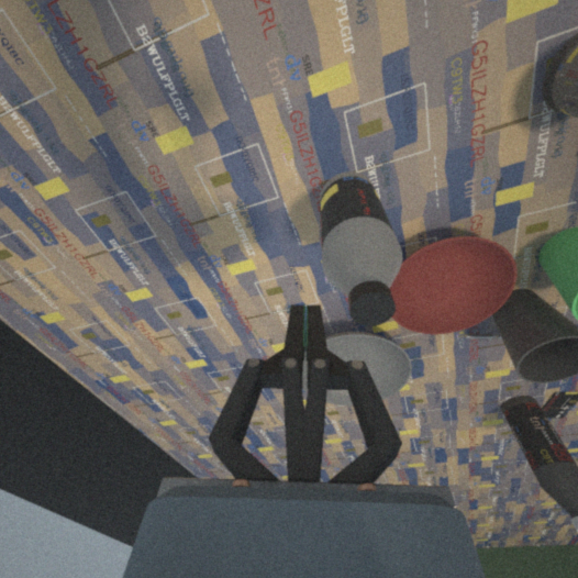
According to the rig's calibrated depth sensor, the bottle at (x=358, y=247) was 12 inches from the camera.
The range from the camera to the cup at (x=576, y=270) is 16.8 inches.
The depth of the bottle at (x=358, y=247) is 12 inches.
